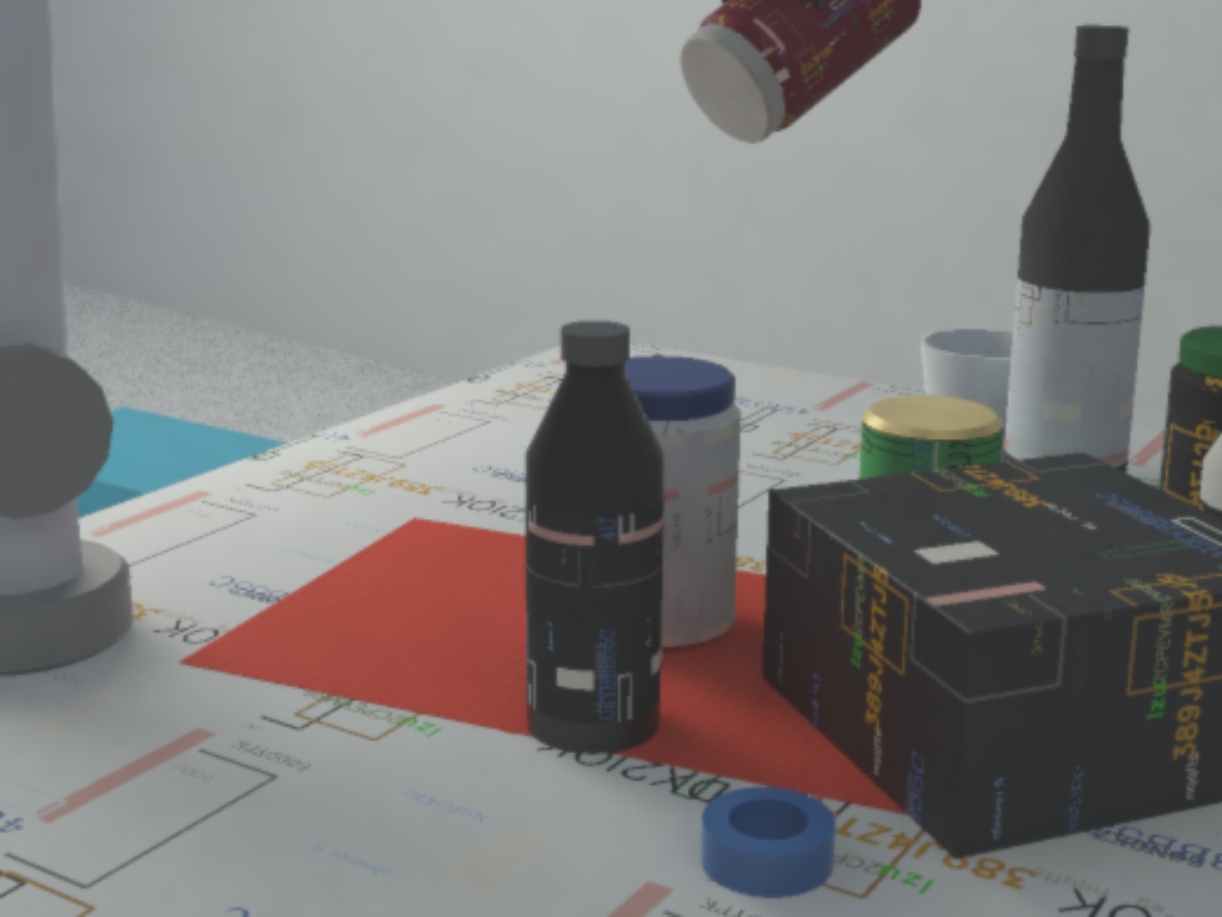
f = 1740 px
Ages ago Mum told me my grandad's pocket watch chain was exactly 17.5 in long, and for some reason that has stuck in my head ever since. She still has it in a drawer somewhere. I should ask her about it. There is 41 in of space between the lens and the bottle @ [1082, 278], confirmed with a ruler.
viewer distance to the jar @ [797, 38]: 41 in
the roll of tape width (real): 2.1 in
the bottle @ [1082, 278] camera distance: 41 in
